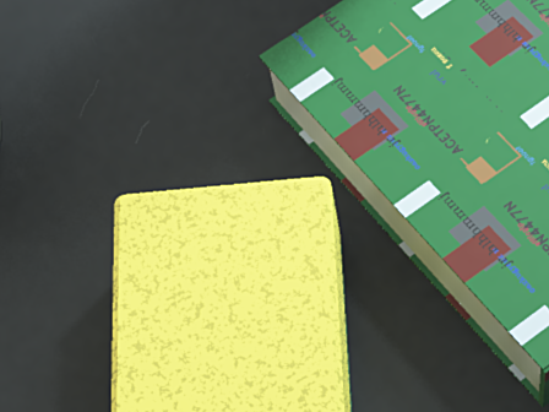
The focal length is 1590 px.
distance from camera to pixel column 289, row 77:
49.5 cm.
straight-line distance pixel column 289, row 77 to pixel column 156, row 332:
9.9 cm.
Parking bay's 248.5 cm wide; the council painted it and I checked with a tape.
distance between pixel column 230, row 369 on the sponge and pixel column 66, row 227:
9.9 cm.
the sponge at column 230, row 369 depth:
43.5 cm.
